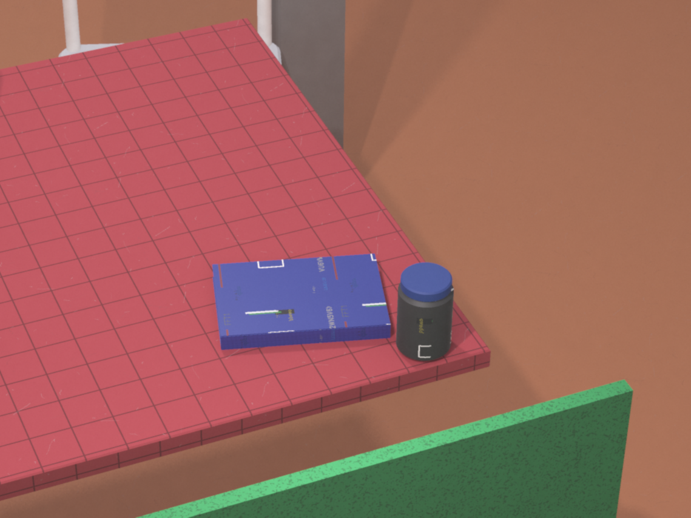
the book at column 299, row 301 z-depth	2.62 m
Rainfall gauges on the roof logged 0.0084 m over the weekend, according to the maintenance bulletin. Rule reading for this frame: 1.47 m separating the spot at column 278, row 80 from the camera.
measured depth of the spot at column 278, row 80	1.47 m
